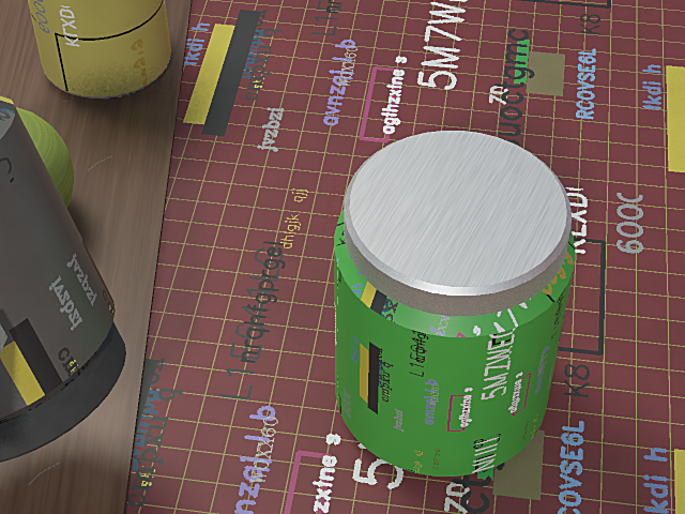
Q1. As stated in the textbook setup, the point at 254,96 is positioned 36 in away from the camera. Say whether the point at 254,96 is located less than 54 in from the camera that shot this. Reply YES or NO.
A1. YES.

